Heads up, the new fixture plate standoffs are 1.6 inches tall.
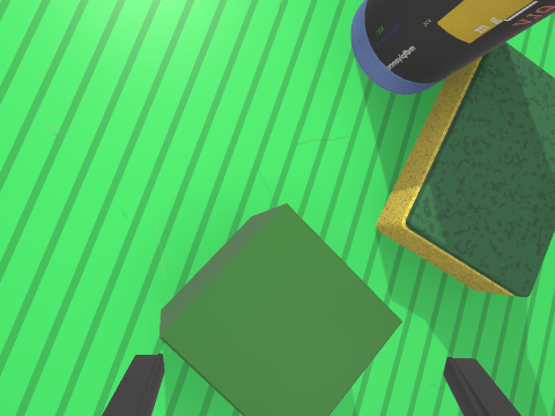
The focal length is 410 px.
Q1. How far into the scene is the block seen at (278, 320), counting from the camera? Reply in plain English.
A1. That's 5 inches.

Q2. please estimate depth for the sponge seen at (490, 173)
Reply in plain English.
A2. Depth: 7.2 inches.

